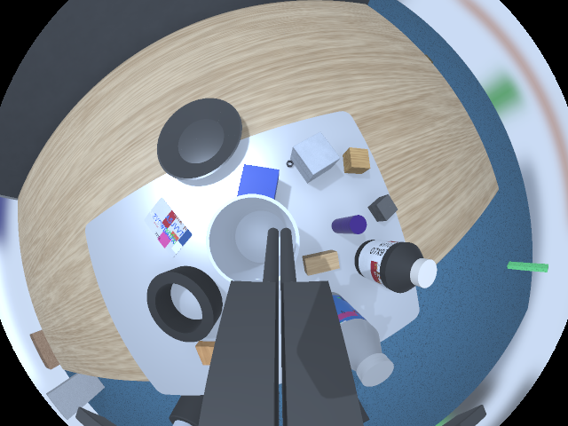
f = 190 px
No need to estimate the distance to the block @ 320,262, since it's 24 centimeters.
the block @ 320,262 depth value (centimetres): 24
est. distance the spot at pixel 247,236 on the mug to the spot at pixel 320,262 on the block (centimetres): 11
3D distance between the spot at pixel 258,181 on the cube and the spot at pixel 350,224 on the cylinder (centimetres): 12
